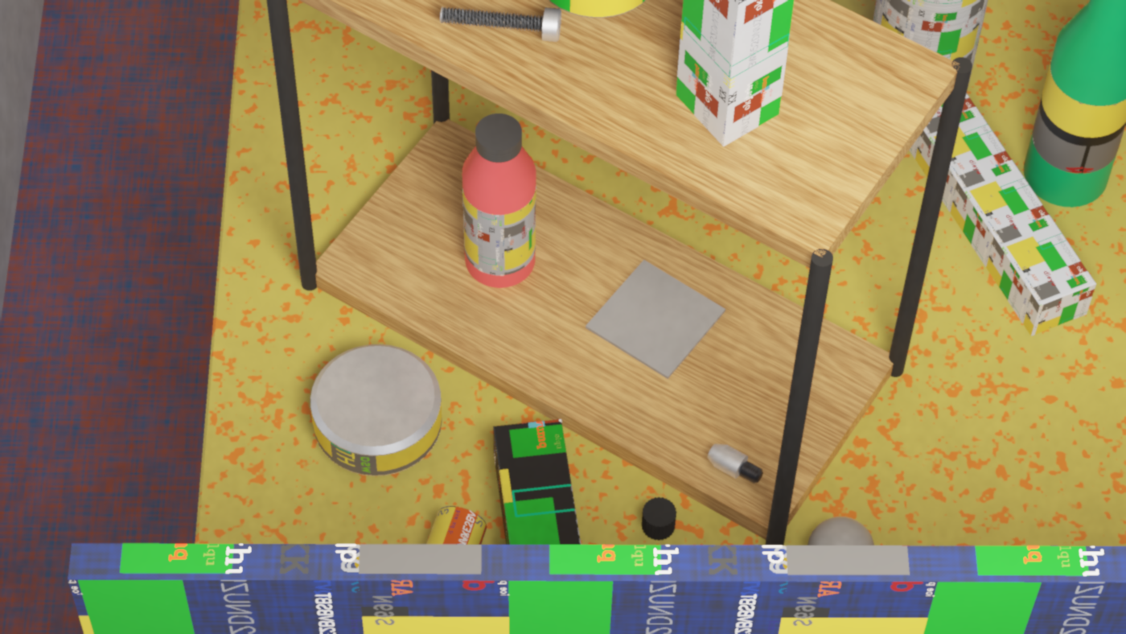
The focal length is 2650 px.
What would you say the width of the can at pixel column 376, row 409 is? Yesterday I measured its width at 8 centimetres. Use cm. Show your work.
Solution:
True size ≈ 8.0 cm (given)
No estimate is needed, so the answer is 8.0 cm.
